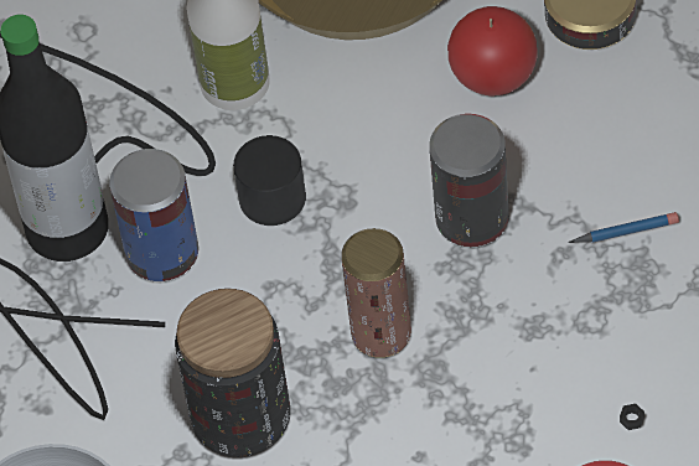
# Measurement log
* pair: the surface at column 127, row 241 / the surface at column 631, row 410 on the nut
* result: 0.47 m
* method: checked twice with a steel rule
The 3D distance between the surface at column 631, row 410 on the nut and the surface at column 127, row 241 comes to 0.47 m.
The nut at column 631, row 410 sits 3.03 m from the camera.
